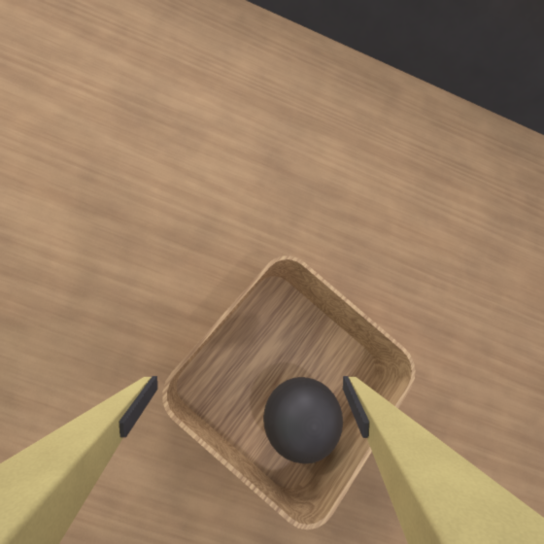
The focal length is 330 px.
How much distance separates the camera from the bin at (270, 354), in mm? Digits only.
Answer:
287
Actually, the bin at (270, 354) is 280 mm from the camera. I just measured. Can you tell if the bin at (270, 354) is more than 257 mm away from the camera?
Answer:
yes
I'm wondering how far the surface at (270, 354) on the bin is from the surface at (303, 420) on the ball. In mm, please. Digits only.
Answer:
73
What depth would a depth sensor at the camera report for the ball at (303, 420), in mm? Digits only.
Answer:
217
